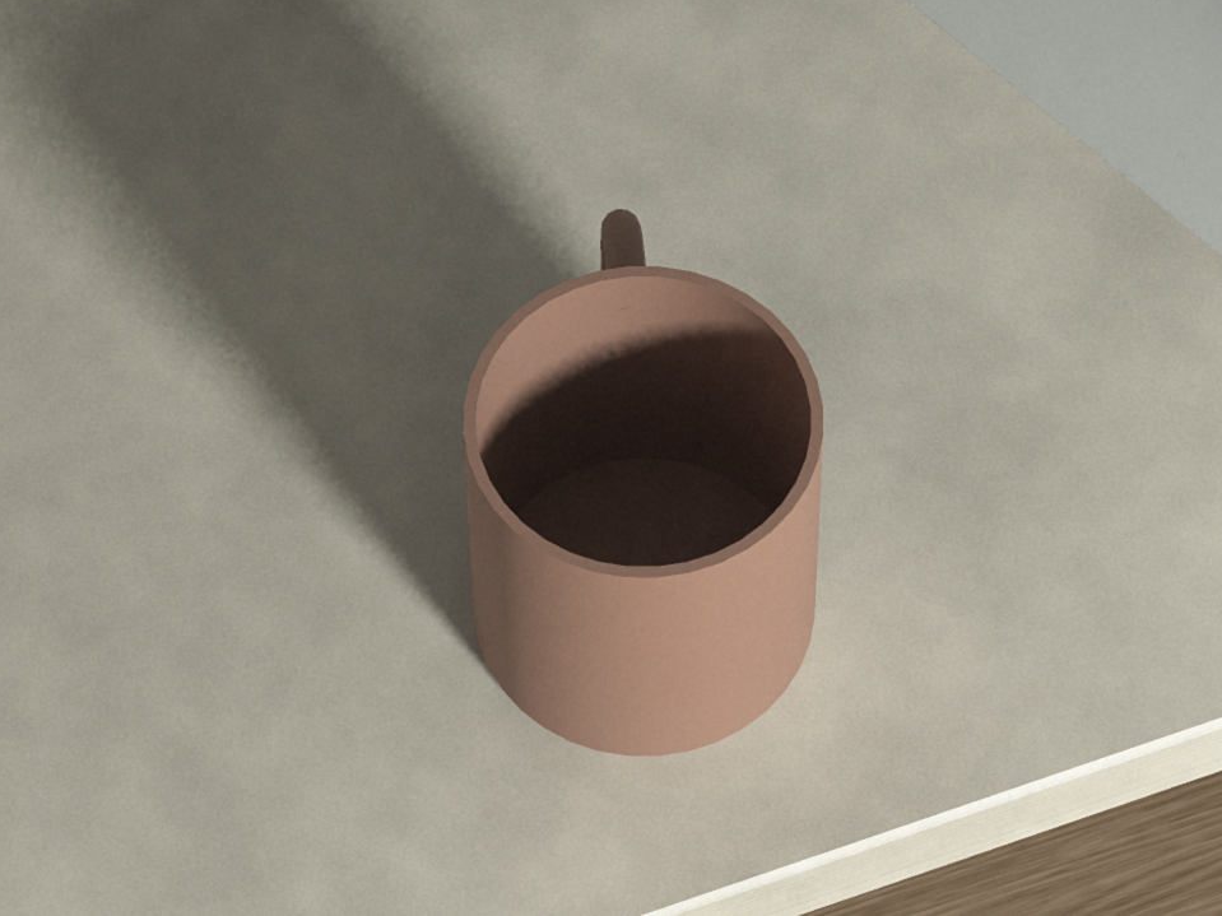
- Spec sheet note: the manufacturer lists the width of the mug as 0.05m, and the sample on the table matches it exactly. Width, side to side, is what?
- 0.05m
